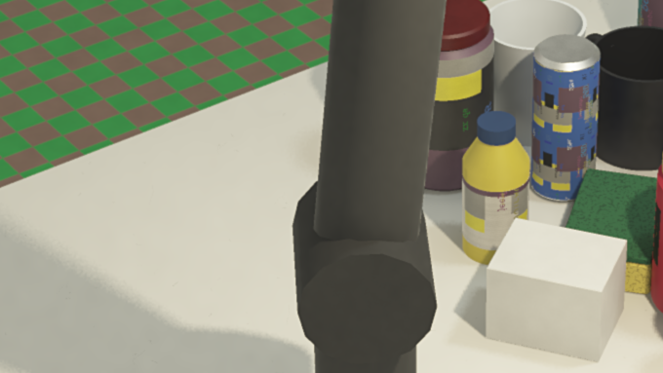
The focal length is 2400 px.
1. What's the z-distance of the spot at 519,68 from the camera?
1.99 metres
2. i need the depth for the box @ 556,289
1.78 metres
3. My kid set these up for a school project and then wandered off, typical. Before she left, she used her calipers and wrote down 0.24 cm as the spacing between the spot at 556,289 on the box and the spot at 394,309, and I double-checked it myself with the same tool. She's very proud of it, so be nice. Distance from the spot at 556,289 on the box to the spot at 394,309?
I think there's been a mix-up: it looks like 0.24 metres, not 0.24 cm.
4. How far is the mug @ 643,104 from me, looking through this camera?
1.97 metres
